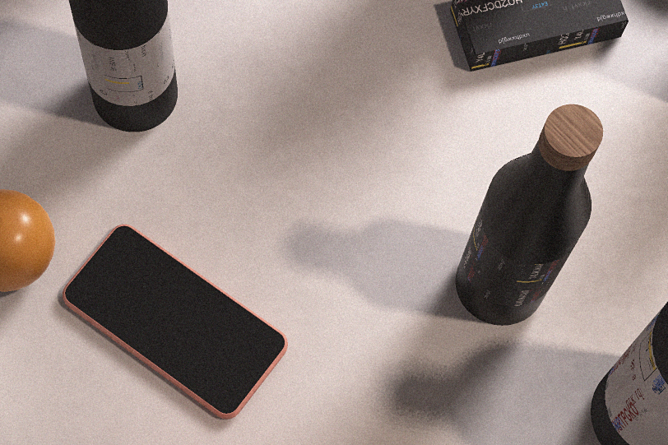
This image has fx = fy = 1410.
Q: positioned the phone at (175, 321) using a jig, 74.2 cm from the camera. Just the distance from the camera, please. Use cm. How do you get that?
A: Depth = 74.2 cm, as given
No estimate is needed, so the answer is 74.2 cm.
